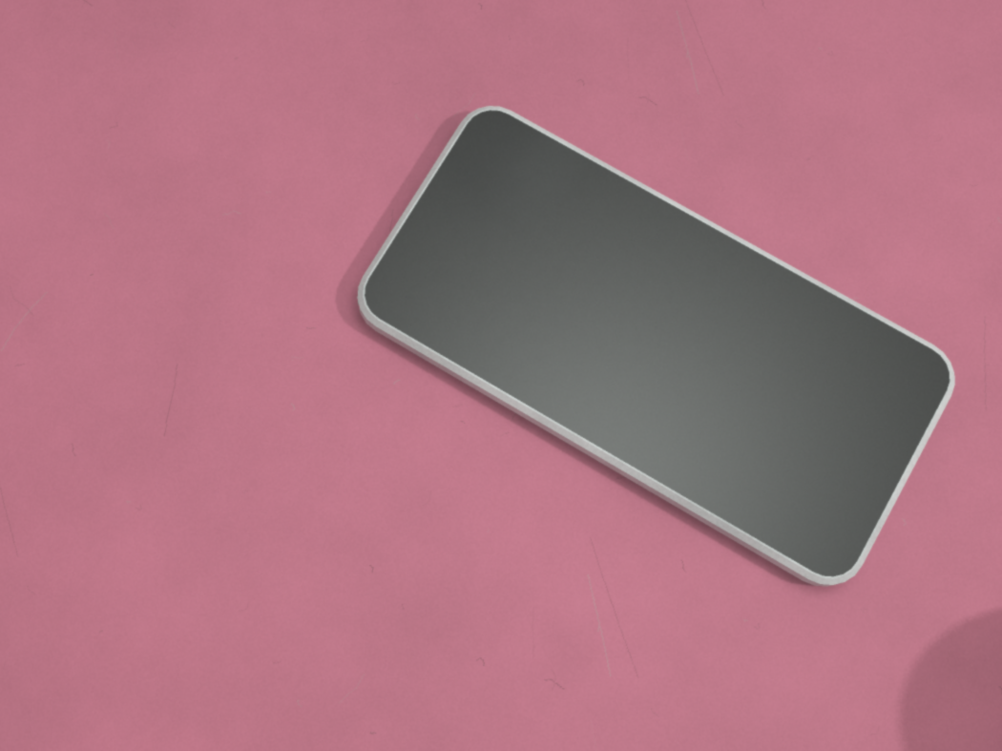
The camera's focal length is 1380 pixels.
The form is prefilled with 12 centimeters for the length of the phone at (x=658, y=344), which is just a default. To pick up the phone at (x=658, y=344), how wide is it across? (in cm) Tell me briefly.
7.5 cm or so.
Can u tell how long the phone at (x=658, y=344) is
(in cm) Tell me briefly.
Estimated 15.3 cm.
